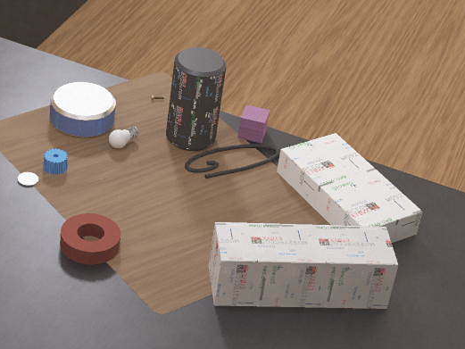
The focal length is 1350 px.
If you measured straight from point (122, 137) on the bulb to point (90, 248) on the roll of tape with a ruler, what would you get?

0.22 m

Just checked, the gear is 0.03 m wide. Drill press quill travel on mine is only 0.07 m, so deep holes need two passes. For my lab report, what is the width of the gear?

0.03 m

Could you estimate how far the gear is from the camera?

1.76 m

